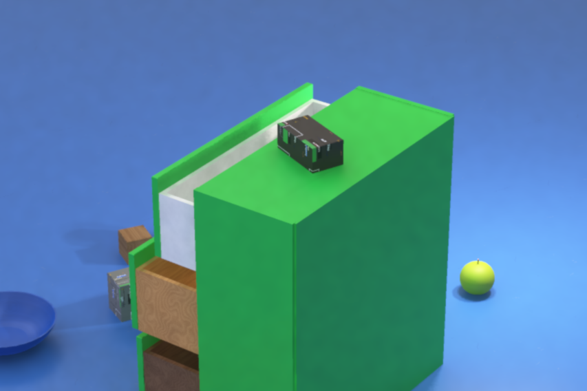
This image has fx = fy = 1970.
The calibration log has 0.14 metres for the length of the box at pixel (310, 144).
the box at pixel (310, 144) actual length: 0.14 metres
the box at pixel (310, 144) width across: 0.08 metres
